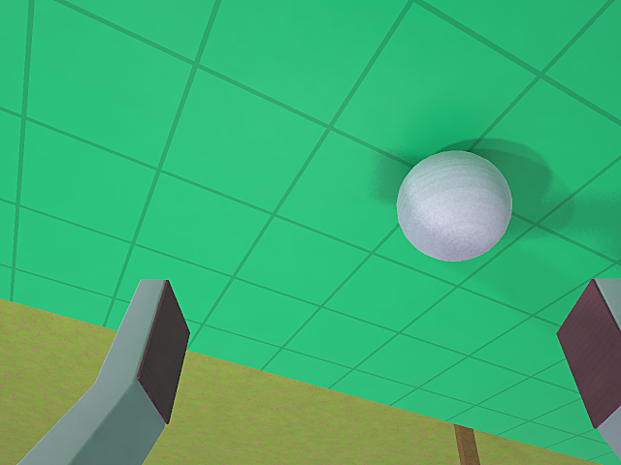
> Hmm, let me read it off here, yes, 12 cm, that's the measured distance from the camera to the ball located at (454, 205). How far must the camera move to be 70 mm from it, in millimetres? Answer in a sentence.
Going by the figure you gave, it's 50 mm.
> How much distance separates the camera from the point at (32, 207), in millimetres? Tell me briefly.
Depth: 166 mm.
